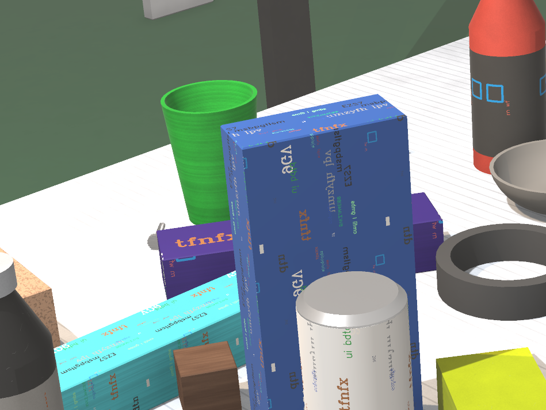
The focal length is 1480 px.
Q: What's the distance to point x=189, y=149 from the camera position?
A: The range from the camera to point x=189, y=149 is 42.5 inches.
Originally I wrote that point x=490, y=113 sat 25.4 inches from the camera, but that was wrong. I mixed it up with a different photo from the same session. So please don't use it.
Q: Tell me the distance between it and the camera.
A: The camera depth at point x=490, y=113 is 44.7 inches.
